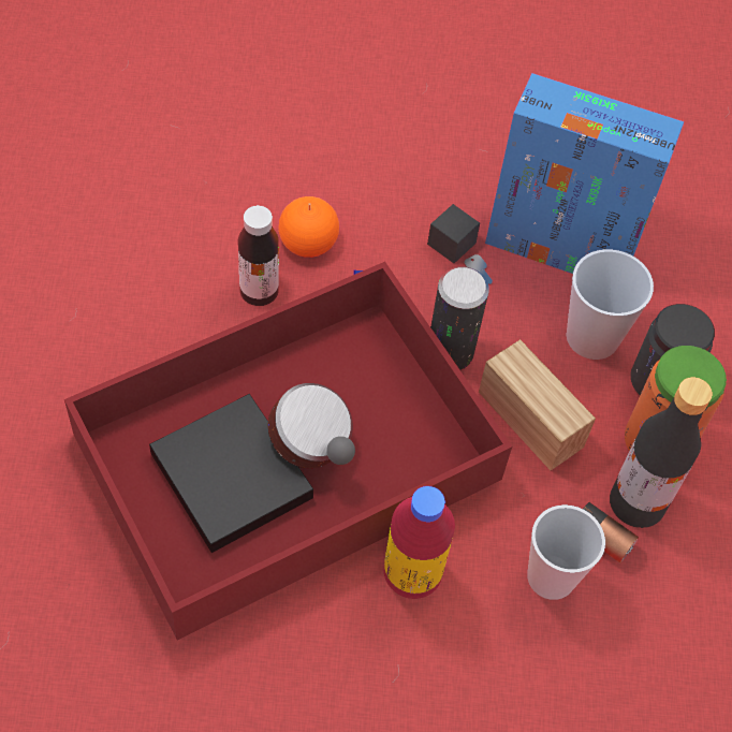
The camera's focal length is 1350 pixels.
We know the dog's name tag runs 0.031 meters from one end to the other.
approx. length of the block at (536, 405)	0.13 meters
